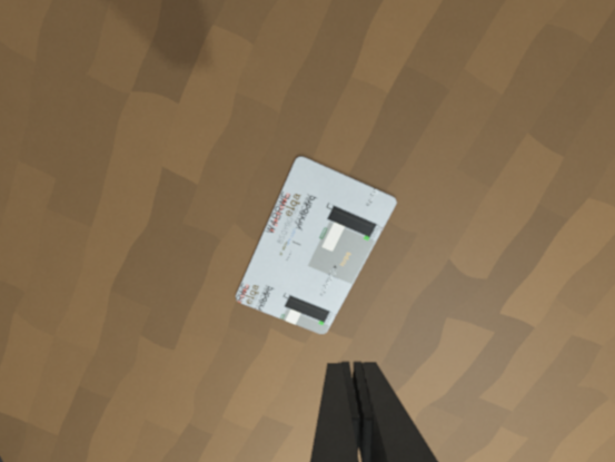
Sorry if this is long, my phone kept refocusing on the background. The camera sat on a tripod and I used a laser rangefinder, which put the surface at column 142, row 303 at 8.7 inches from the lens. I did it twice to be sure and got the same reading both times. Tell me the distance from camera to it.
Depth: 8.7 inches.
